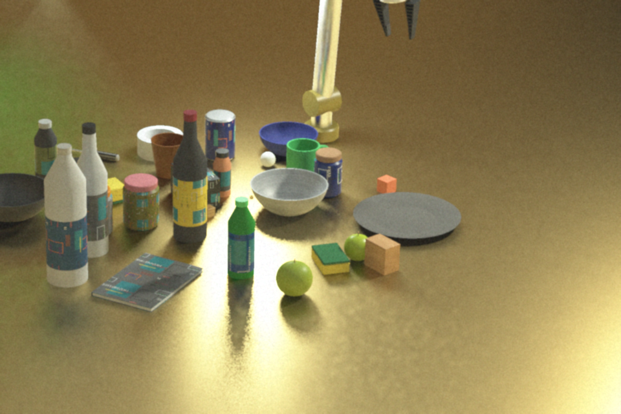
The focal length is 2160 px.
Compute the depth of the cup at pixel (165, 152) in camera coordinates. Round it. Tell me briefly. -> Estimated at 5.1 metres.
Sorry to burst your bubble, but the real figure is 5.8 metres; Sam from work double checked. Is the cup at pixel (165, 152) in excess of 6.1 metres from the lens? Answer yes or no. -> no
